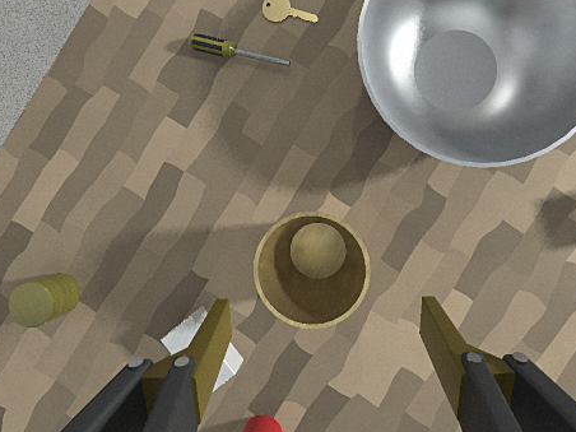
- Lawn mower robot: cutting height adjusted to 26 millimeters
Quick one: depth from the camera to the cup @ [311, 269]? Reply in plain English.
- Somewhere near 312 millimeters.
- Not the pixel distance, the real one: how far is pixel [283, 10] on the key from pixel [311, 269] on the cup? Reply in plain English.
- It comes to 229 millimeters.
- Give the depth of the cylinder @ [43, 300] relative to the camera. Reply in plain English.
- It's about 319 millimeters away.
